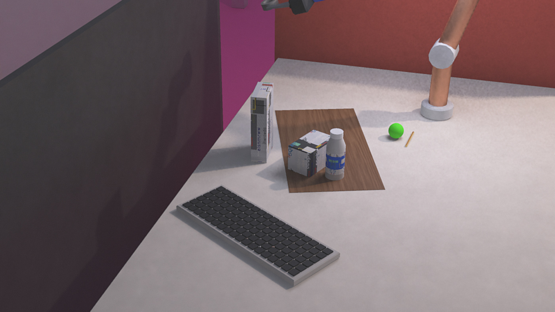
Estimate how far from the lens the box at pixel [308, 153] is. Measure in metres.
1.71
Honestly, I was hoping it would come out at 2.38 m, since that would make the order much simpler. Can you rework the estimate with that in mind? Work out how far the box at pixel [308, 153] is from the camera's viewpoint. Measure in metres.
1.71
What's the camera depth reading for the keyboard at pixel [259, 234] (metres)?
1.51
